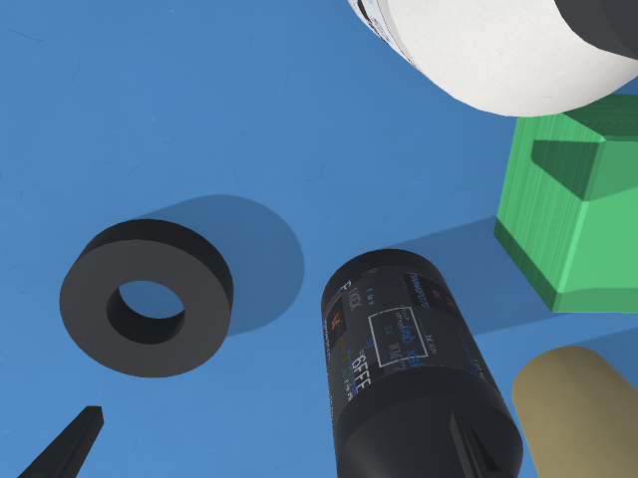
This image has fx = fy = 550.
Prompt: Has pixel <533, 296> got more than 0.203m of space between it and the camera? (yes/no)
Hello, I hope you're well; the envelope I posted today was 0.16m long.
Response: Yes.

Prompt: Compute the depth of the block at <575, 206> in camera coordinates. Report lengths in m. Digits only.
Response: 0.172

